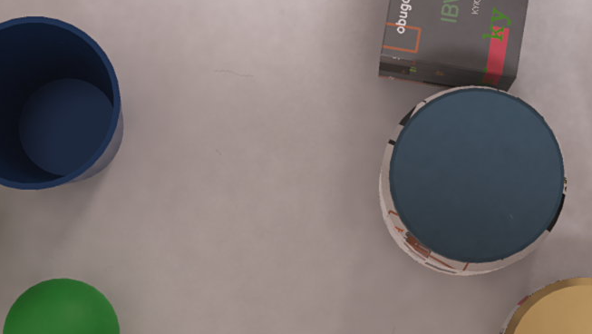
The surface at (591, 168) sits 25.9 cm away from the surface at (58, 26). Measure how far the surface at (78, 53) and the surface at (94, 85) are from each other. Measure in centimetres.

5 cm

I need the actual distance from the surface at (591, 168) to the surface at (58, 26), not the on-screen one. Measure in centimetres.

25.9 cm

